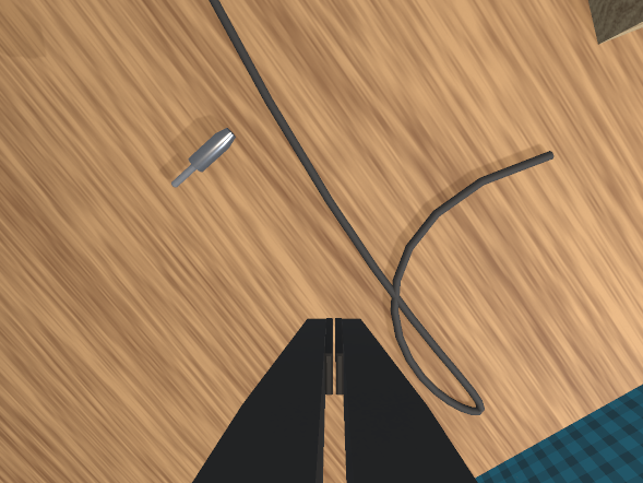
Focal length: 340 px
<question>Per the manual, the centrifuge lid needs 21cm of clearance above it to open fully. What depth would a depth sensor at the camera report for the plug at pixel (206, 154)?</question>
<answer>Approximately 18.8cm.</answer>
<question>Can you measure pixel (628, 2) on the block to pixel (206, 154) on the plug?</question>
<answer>The distance is about 21.6cm.</answer>
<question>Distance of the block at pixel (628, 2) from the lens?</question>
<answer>About 15.3cm.</answer>
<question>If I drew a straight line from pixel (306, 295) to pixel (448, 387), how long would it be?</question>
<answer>10.8cm or so.</answer>
